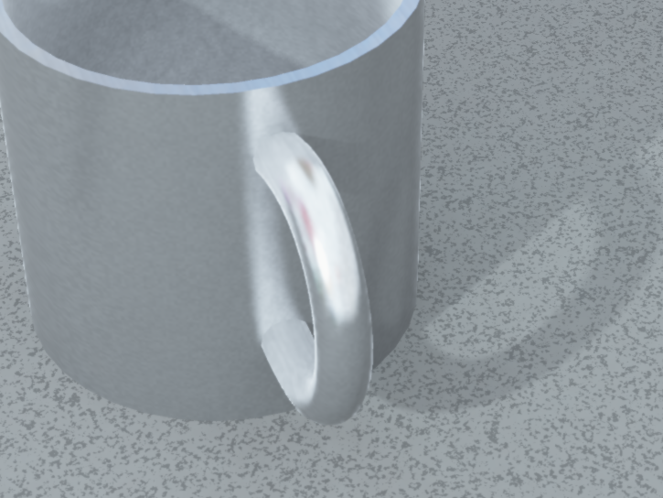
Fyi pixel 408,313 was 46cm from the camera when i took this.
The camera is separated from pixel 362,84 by 39.4cm.
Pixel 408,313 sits 46cm from the camera.
